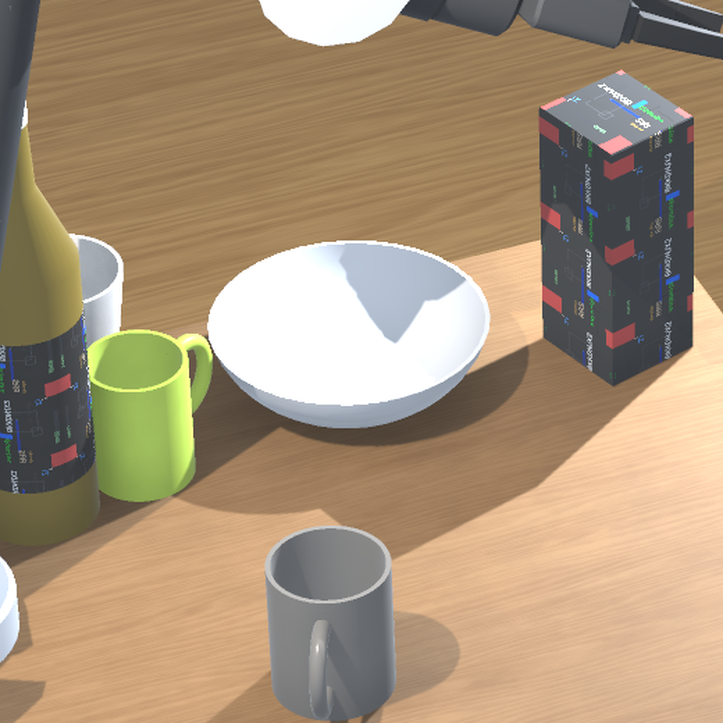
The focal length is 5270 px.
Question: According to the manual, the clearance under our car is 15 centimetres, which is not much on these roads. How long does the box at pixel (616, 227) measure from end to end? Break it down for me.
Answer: Distance ≈ 331.5 cm
Endpoints: (615, 73), (620, 381)
Apparent size = √((620 - 615)² + (381 - 73)²) = 308 px
Actual size = distance × apparent size / focal length = 331.5 × 308 / 5270 = 19.4 cm
